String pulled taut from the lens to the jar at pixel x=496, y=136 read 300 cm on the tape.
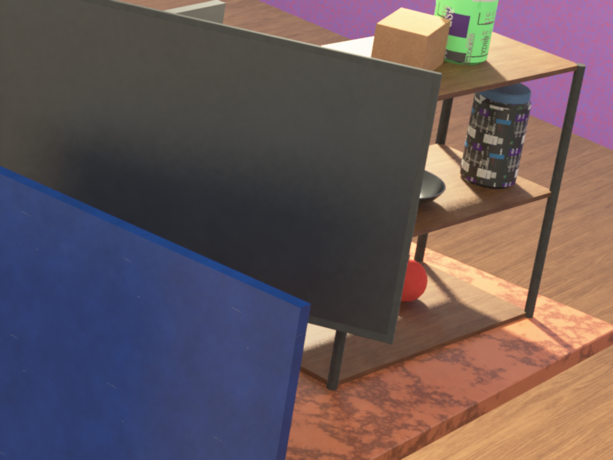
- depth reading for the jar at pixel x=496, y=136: 300 cm
